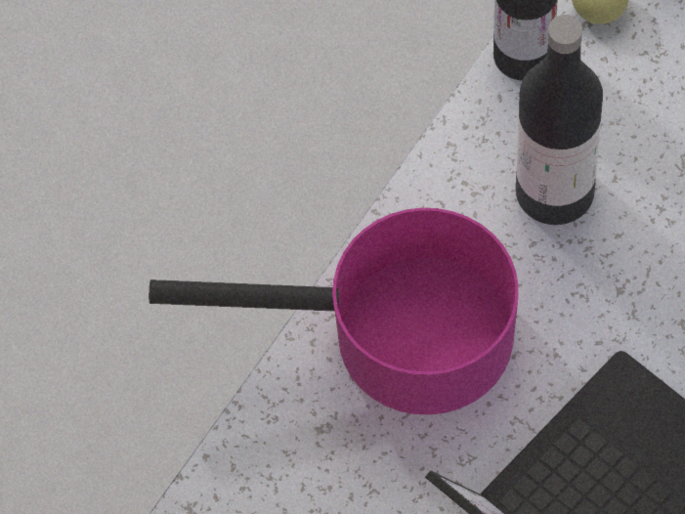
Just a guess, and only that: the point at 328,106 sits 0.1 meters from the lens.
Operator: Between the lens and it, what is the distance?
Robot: Approx. 4.3 meters.
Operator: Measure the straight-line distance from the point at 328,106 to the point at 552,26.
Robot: Approx. 1.38 meters.
